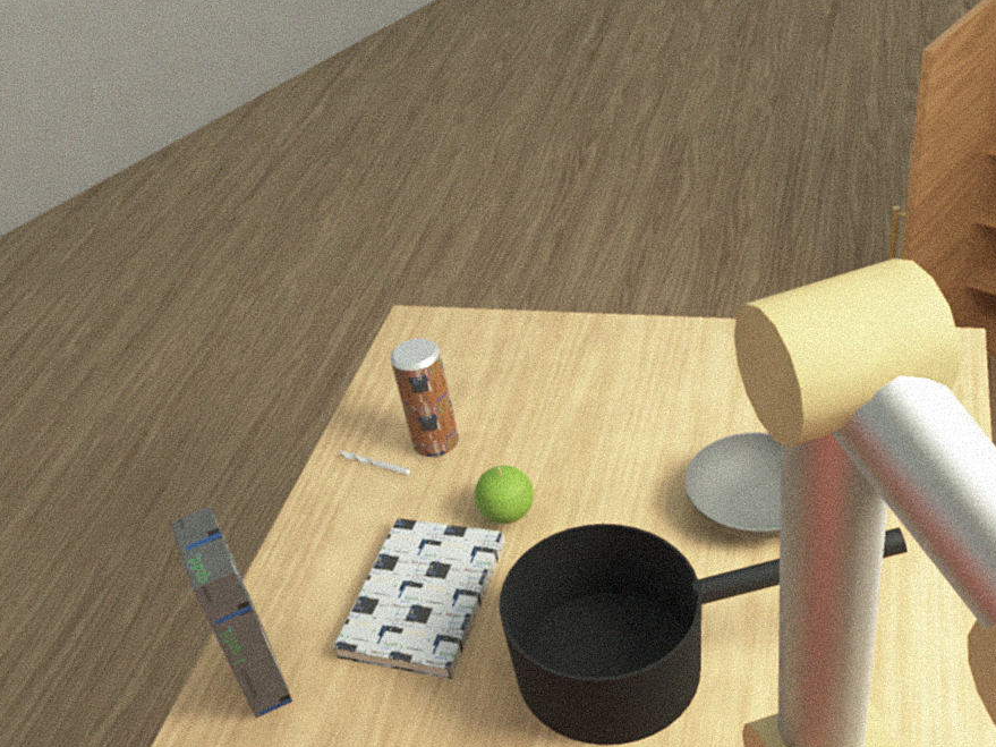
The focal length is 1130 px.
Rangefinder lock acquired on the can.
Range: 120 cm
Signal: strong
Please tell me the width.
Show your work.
Depth: about 120.0 cm, as given
Edges: (402, 403), (447, 392)
Span in pixels = sqrt((447 - 402)^2 + (403 - 392)^2) = 46 px
Physical span = depth * span in pixels / focal length = 120.0 * 46 / 1130 = 4.9 cm
